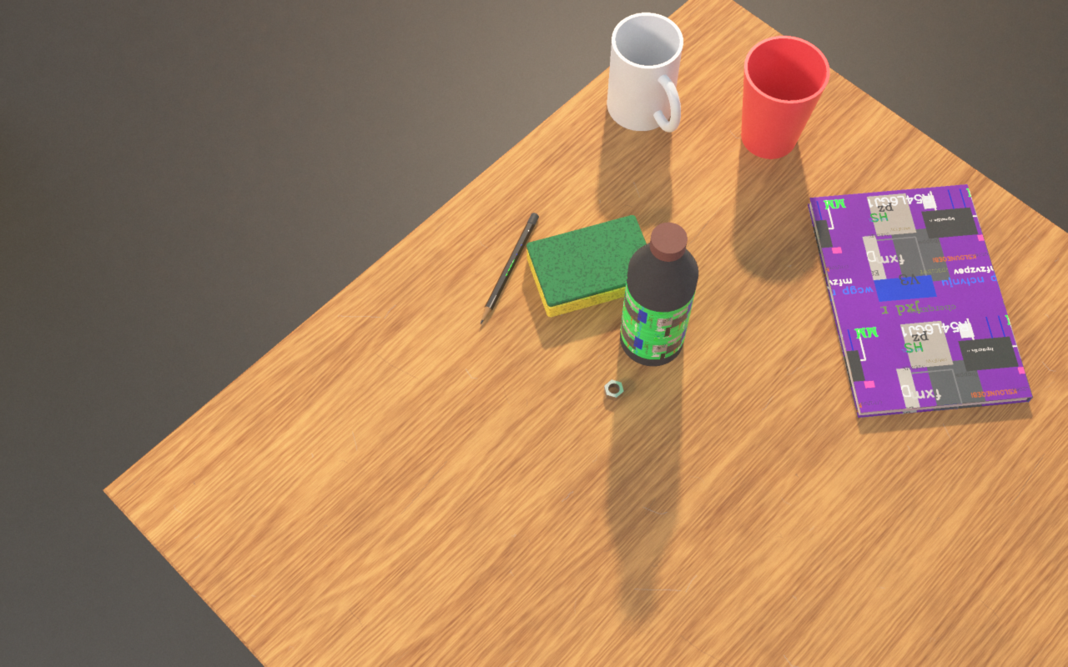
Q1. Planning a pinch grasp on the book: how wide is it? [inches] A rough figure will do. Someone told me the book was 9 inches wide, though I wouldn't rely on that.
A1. 6 inches

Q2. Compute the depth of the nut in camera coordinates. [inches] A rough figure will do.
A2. 45 inches

